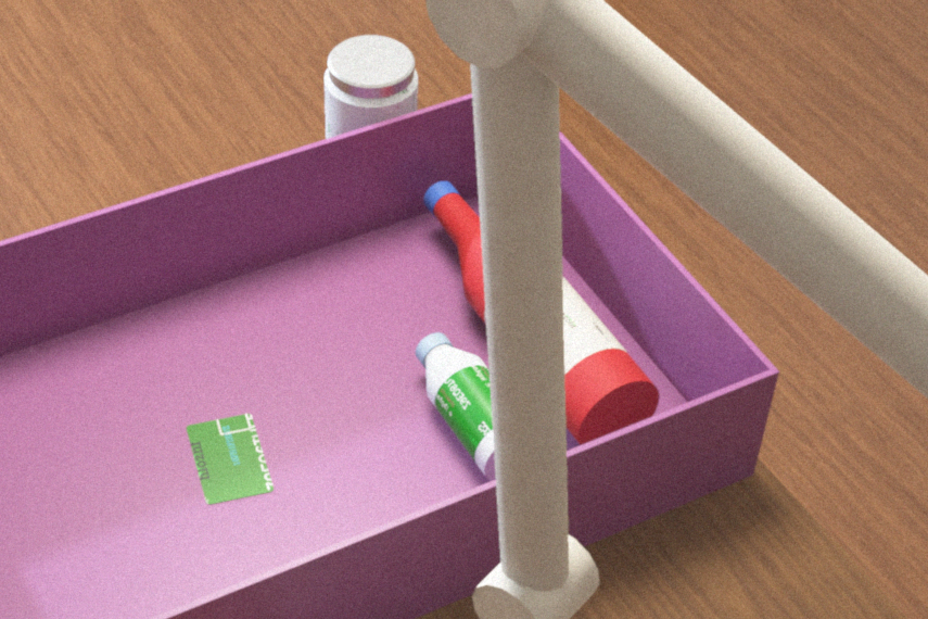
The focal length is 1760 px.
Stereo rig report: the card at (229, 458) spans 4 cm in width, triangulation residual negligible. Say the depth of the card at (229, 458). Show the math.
True size ≈ 4.0 cm (as stated)
Endpoints: (196, 467), (260, 450)
Apparent size = √((260 − 196)² + (467 − 450)²) = 66 px
Depth = focal length × true size ÷ apparent size = 1760 × 4.0 ÷ 66 = 106.7 cm
